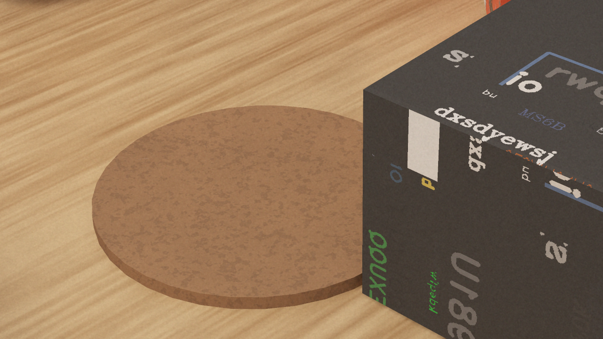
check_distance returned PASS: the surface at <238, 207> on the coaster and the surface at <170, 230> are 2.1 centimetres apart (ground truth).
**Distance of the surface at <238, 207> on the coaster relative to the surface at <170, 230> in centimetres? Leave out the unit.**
2.1

